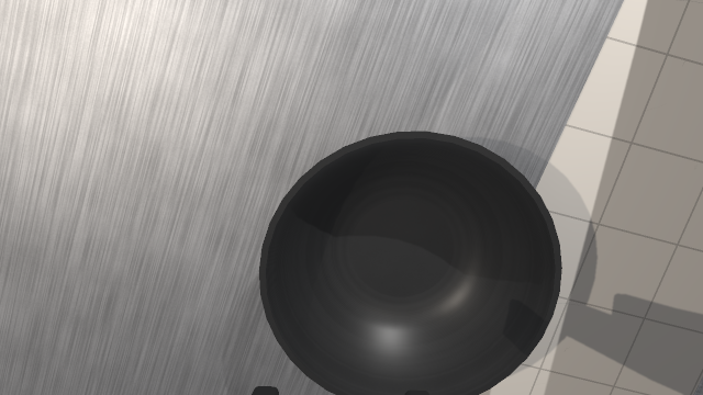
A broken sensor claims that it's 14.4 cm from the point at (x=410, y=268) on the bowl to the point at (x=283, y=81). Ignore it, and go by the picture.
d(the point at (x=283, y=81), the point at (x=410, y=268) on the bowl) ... 11.6 cm
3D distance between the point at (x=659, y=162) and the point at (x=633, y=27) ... 7 cm
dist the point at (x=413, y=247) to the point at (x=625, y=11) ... 15.3 cm
